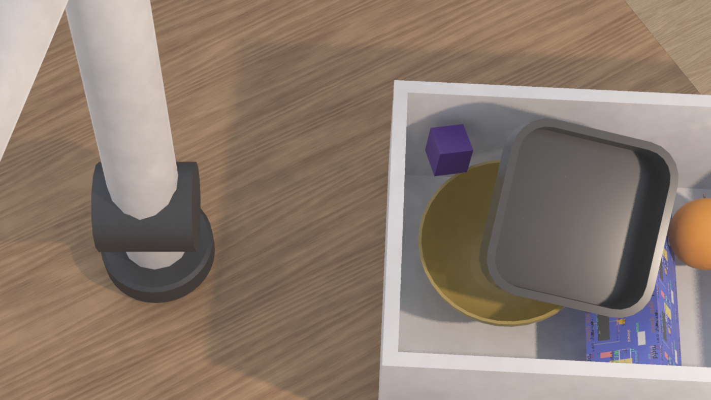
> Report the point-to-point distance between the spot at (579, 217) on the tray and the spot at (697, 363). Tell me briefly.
Roughly 0.21 metres.
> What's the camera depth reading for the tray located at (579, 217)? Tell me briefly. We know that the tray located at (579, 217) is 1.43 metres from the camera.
1.43 metres, as you mentioned.
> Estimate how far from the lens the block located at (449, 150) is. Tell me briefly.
The camera is 1.47 metres from the block located at (449, 150).
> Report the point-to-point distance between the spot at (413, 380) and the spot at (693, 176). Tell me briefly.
I get 0.45 metres.
